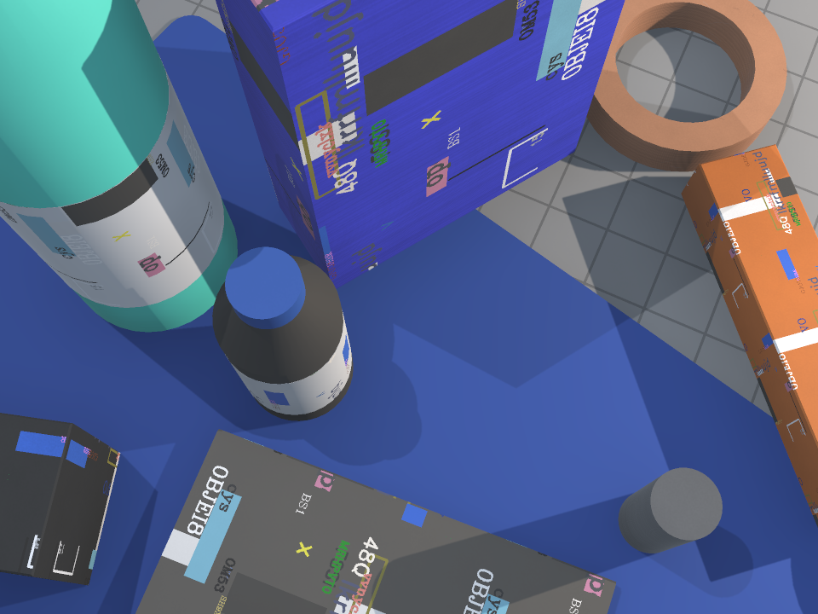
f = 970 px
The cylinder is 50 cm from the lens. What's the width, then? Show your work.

Depth ≈ 50.0 cm (from the question)
Edges: (658, 477), (680, 544)
Apparent span = sqrt((680 - 658)^2 + (544 - 477)^2) = 71 px
True span = depth * apparent span / focal length = 50.0 * 71 / 970 = 3.7 cm
